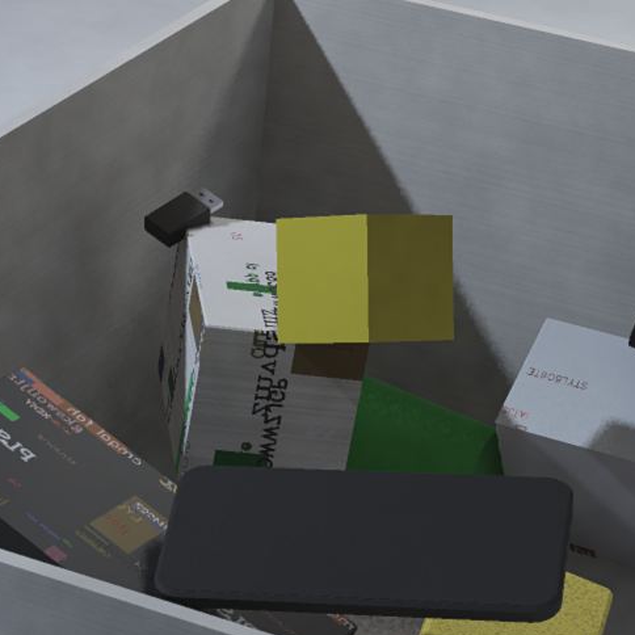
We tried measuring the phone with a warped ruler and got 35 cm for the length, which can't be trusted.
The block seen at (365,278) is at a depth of 133 cm.
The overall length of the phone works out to 15 cm.
